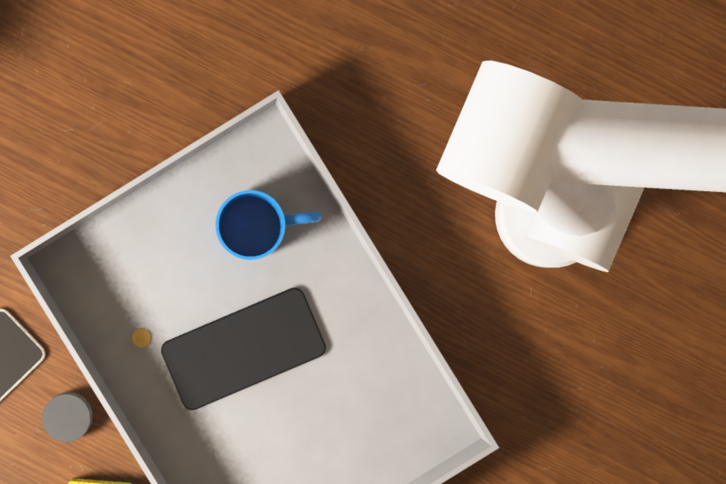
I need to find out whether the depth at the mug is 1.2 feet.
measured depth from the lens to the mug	5.6 feet.
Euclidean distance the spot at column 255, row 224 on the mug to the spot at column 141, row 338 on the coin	0.5 feet.
